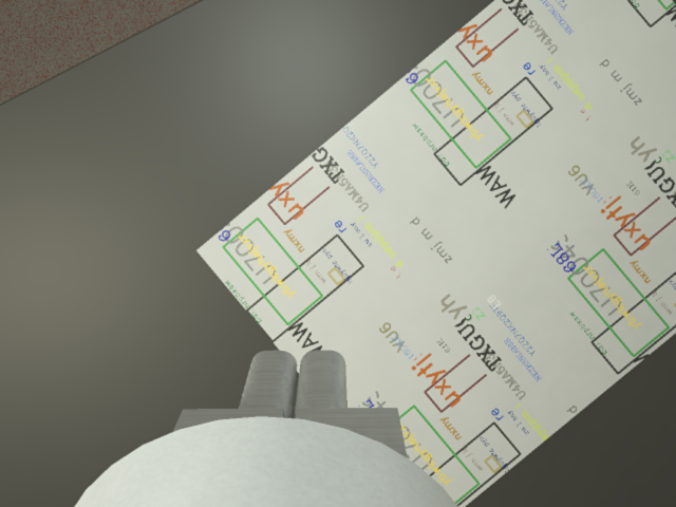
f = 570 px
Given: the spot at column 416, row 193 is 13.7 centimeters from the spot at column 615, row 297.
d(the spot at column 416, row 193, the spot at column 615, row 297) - 13.7 centimeters
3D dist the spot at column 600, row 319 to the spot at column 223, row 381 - 23.5 centimeters
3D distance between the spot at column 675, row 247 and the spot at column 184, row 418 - 32.6 centimeters
